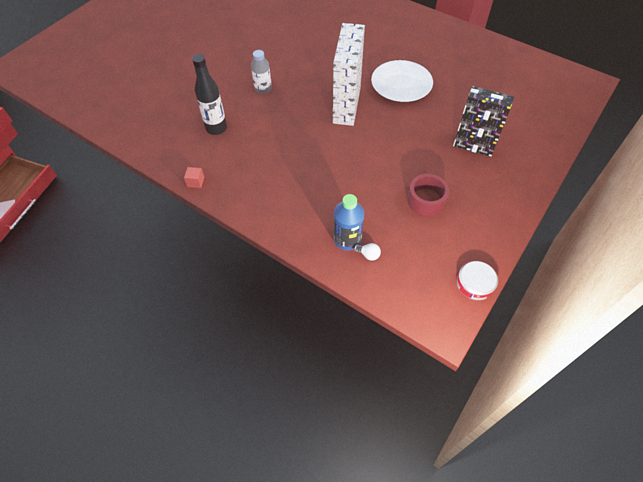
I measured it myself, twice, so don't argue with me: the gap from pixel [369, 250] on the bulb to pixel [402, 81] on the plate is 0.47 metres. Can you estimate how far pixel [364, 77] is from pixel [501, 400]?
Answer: Around 0.74 metres.
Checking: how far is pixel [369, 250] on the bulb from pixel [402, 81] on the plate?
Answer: 0.47 metres.
